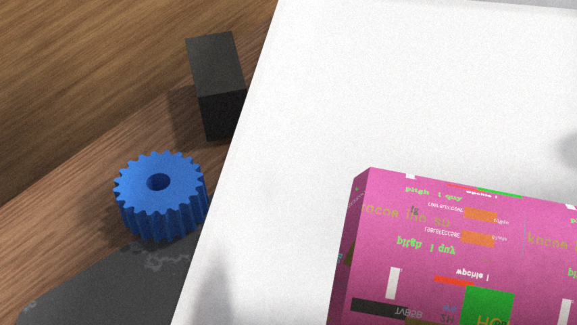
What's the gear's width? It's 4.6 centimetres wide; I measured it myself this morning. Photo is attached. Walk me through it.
True size = 4.6 cm (given)
No estimate is needed, so the answer is 4.6 cm.
